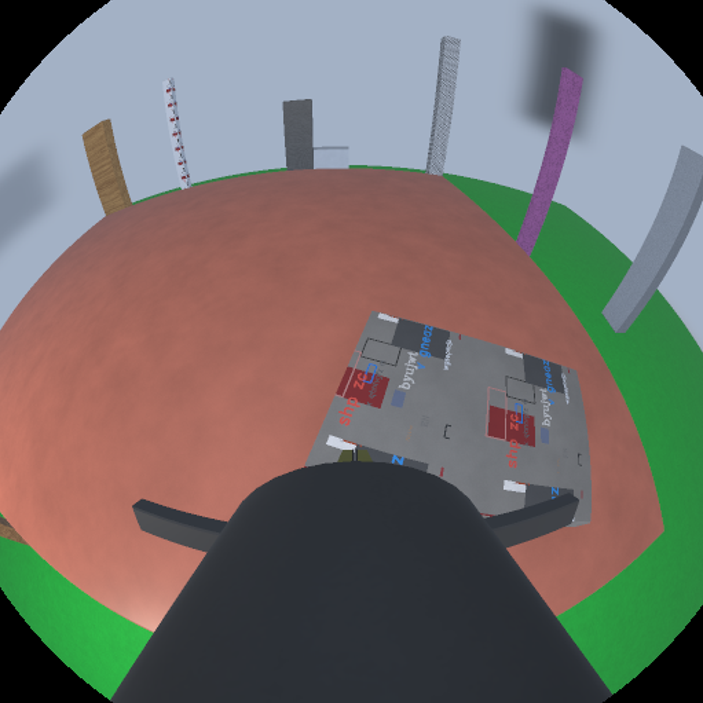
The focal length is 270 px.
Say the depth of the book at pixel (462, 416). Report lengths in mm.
171

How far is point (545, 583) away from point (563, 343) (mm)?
253

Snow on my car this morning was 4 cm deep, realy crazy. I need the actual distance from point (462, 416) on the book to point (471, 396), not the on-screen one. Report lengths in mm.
18

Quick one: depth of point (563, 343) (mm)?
244

